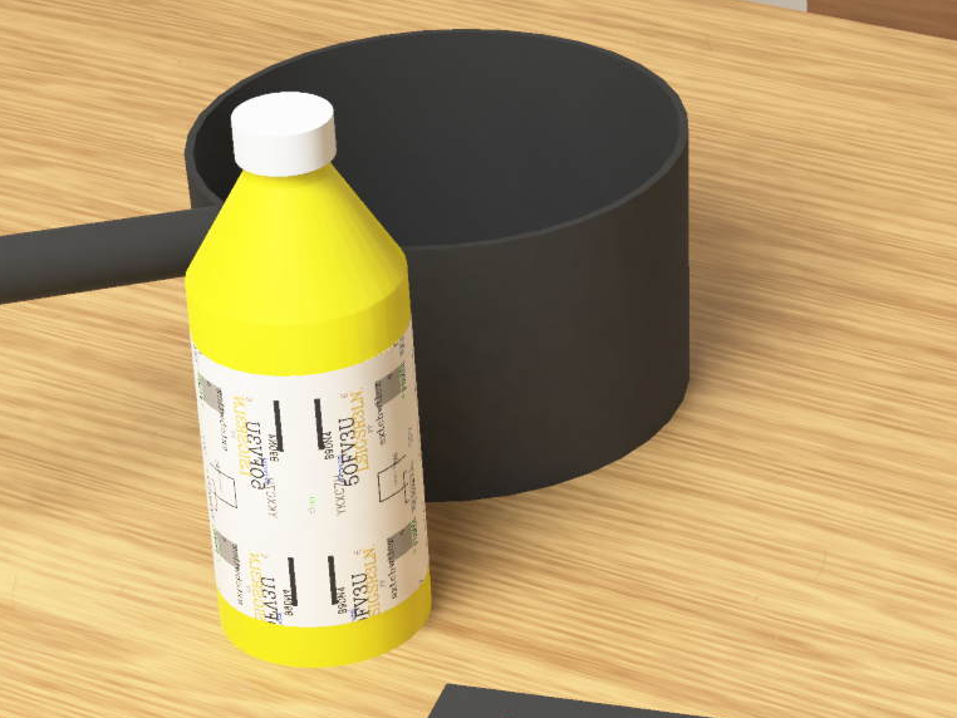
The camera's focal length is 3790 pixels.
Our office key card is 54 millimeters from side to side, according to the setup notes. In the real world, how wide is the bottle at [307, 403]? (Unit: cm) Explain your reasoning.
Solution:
Depth ≈ 113.9 cm
Endpoints: (196, 390), (415, 369)
Span in pixels = √((415 − 196)² + (390 − 369)²) = 220 px
Physical span = depth × span in pixels / focal length = 113.9 × 220 / 3790 = 6.6 cm
